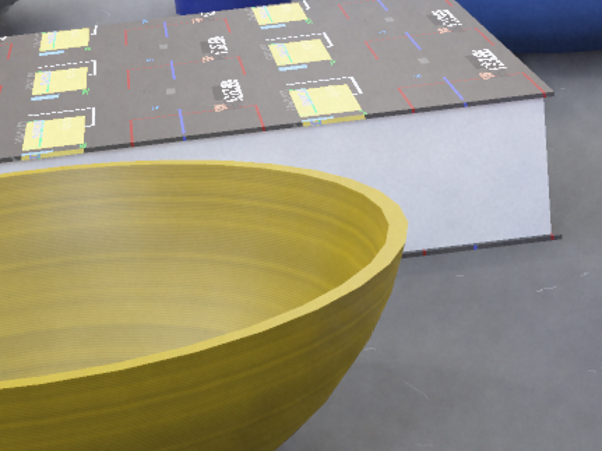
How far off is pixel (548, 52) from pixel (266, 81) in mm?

177

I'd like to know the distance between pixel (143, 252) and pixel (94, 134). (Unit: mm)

64

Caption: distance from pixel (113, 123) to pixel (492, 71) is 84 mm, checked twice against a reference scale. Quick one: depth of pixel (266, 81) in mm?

458

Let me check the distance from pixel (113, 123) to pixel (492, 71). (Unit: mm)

84

